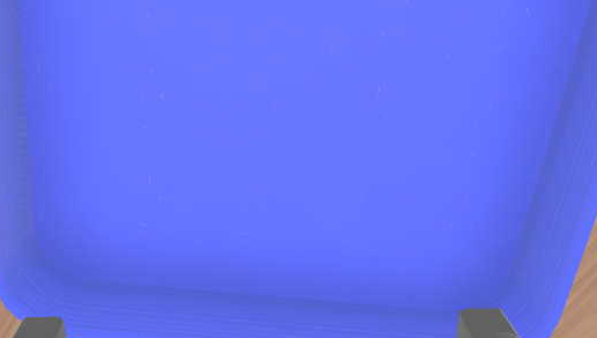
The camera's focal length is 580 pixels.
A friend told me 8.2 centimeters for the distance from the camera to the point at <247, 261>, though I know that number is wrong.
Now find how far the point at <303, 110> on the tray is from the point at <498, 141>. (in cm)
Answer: 9.5 centimeters.
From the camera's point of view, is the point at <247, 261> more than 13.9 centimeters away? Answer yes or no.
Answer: Yes.
